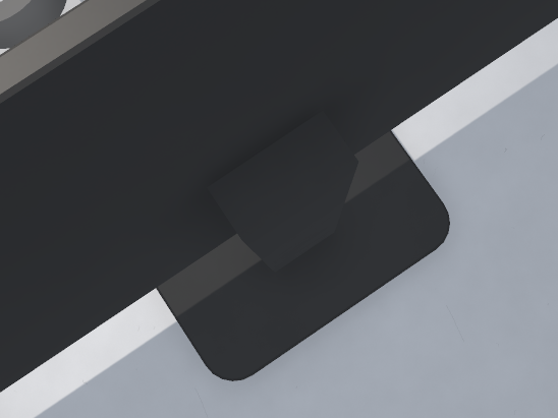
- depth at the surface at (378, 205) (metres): 0.545
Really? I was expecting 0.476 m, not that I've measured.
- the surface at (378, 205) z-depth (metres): 0.545
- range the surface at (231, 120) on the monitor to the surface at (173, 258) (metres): 0.174
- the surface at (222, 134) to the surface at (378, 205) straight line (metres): 0.328
